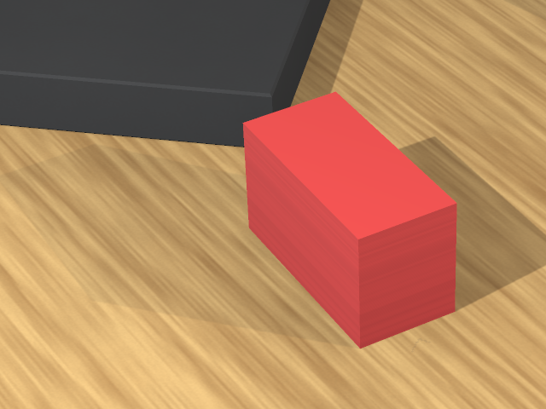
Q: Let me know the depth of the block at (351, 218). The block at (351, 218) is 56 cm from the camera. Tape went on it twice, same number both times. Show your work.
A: Distance ≈ 56.0 cm (given)
No estimate is needed, so the answer is 56.0 cm.
